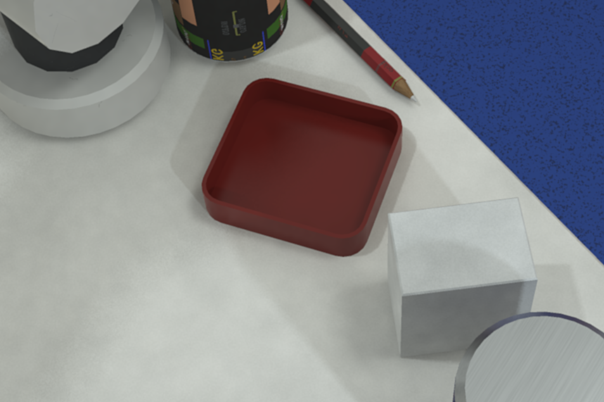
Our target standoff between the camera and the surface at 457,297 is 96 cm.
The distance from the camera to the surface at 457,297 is 58.2 cm.
